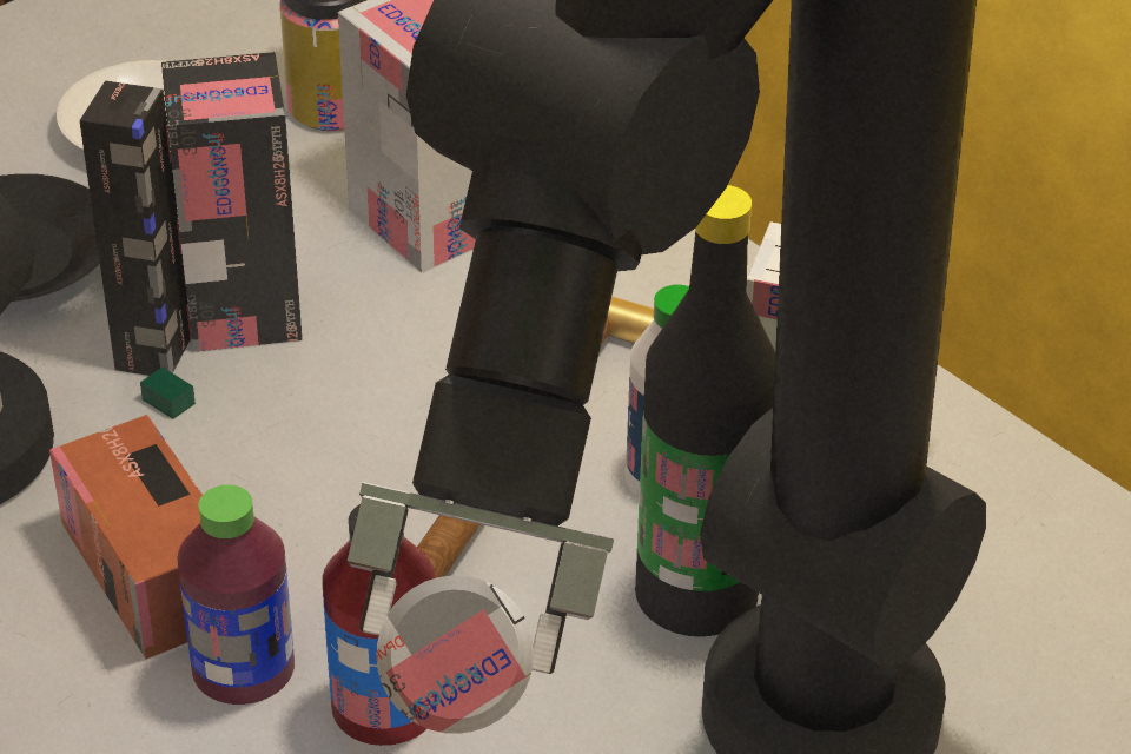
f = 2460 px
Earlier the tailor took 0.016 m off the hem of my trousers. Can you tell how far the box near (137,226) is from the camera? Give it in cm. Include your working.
Real size ≈ 5.7 cm
Edges: (95, 231), (178, 222)
Apparent size = √((178 − 95)² + (231 − 222)²) = 83 px
Distance from the camera = focal length × real size ÷ apparent size = 2460 × 5.7 ÷ 83 = 168.9 cm
